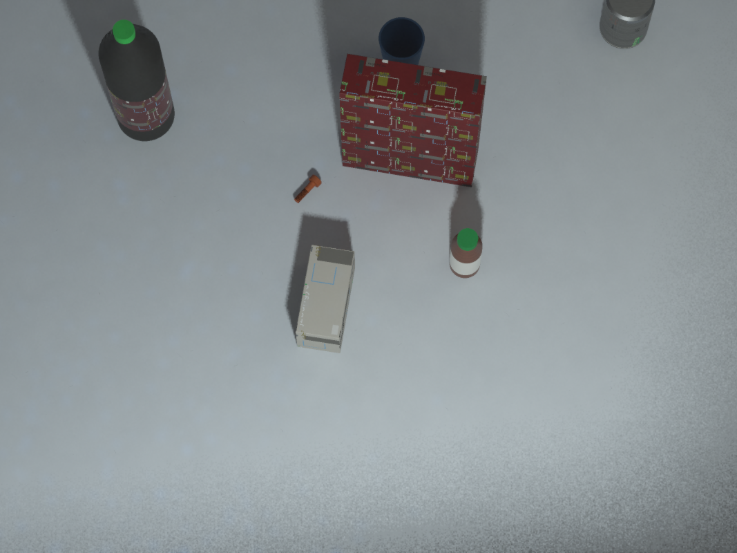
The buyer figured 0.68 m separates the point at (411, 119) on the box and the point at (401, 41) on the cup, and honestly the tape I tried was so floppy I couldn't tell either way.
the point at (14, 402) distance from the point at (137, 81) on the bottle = 0.5 m.
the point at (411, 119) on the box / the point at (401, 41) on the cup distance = 0.27 m.
